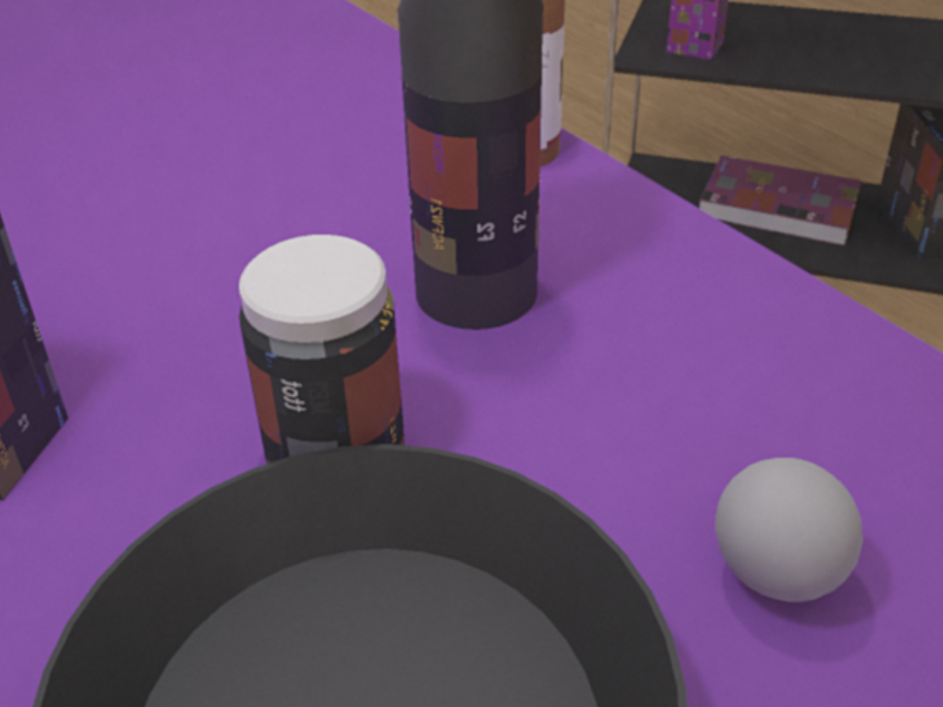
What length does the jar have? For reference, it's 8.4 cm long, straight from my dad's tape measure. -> 8.4 cm end to end.
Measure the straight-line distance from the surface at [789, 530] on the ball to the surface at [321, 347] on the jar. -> It comes to 17.7 cm.
